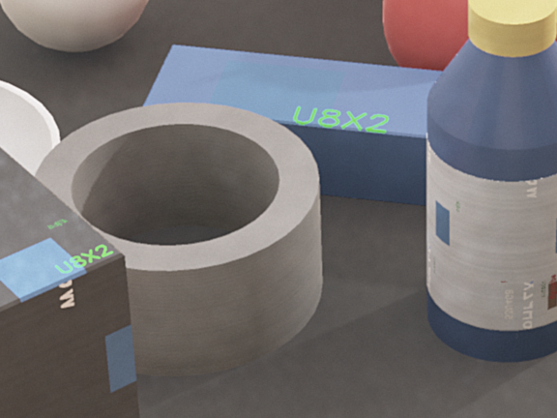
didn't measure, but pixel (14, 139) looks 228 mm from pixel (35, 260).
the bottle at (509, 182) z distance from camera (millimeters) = 846
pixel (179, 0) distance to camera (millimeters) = 1101
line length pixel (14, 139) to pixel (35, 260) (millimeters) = 369
